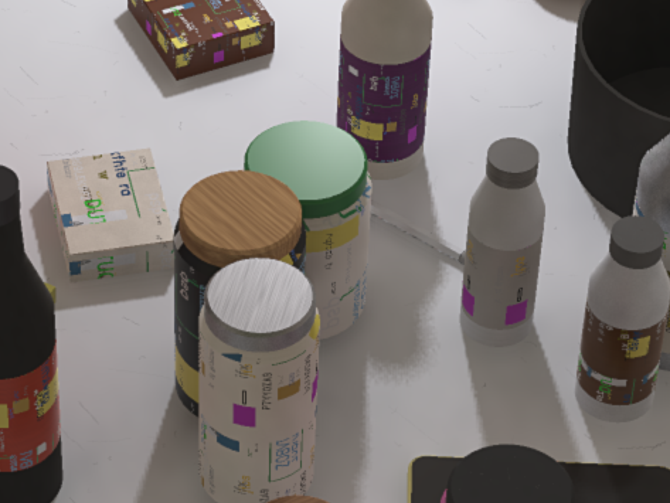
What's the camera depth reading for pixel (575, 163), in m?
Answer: 1.85 m.
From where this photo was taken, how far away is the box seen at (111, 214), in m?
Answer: 1.78 m.
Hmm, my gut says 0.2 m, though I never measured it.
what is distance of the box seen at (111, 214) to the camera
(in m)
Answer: 1.78 m.
